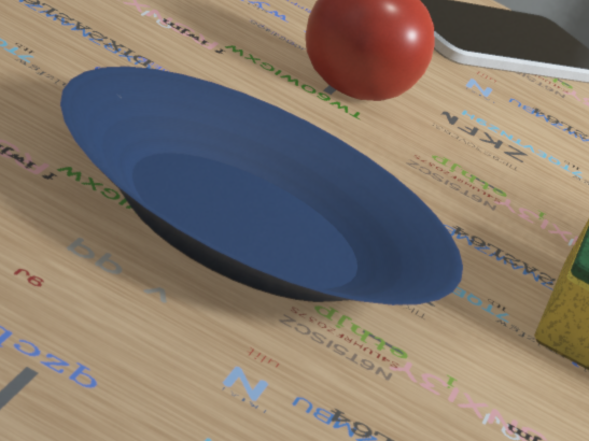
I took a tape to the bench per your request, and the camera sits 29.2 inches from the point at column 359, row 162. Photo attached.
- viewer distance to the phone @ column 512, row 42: 39.1 inches
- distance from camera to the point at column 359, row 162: 29.2 inches
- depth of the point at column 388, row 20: 32.4 inches
